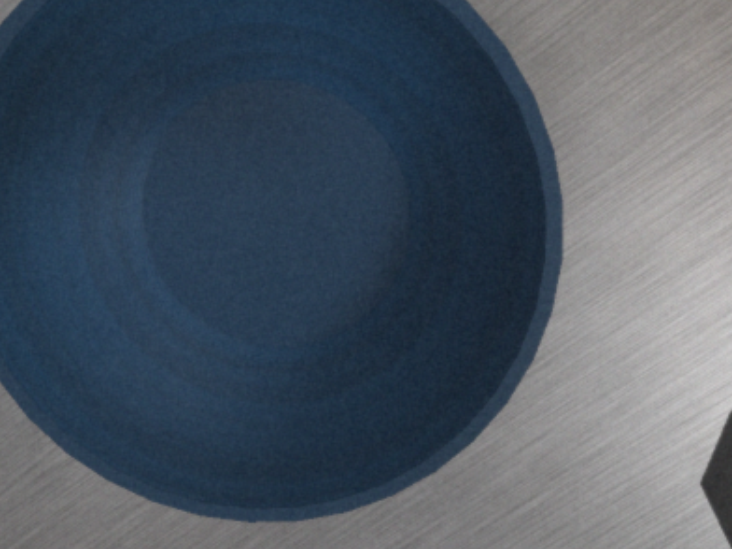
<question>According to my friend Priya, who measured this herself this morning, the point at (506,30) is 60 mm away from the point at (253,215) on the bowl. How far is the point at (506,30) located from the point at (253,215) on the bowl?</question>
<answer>60 mm</answer>
